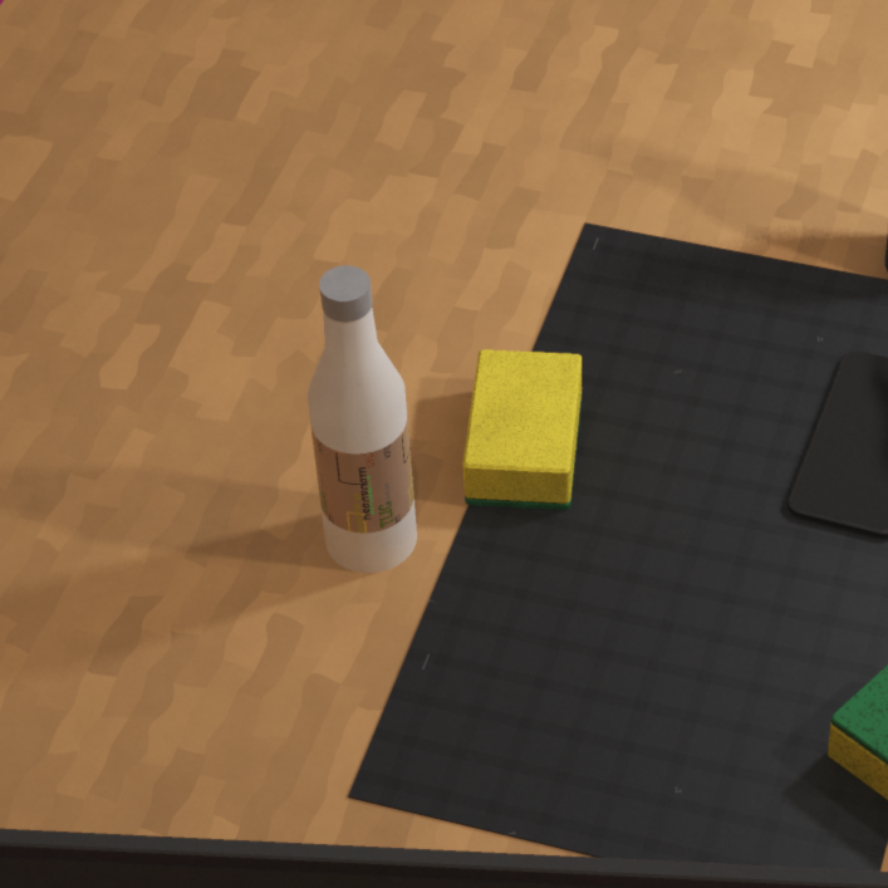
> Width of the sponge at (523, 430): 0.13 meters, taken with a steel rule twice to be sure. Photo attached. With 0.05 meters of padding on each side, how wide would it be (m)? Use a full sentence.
It works out to 0.23 meters.
